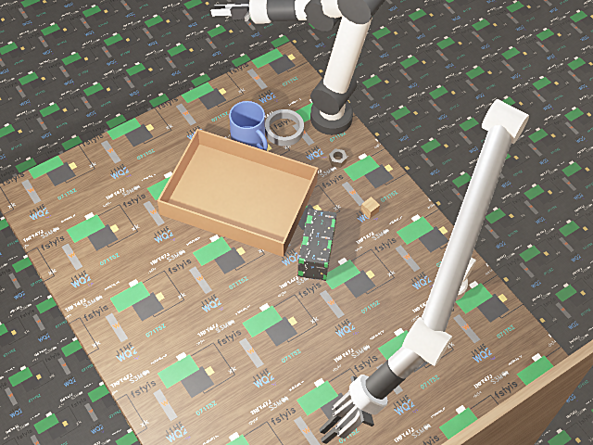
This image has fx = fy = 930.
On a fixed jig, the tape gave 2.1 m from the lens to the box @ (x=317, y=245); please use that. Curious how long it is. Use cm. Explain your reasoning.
Distance from the camera = 210.0 cm, as given
Edge pixels: (310, 278), (322, 211)
Apparent size = √((322 - 310)² + (278 - 211)²) = 68 px
Real size = distance from the camera × apparent size / focal length = 210.0 × 68 / 930 = 15.4 cm
